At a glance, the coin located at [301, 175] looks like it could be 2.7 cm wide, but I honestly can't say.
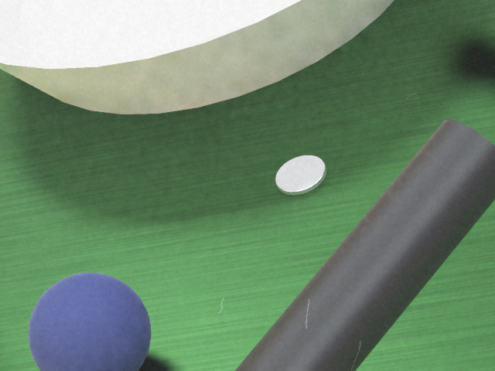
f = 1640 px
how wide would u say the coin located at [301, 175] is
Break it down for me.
Depth ~ 59.1 cm
Endpoints: (277, 186), (324, 163)
Span in pixels = sqrt((324 - 277)**2 + (186 - 163)**2) = 52 px
Physical span = depth * span in pixels / focal length = 59.1 * 52 / 1640 = 1.9 cm
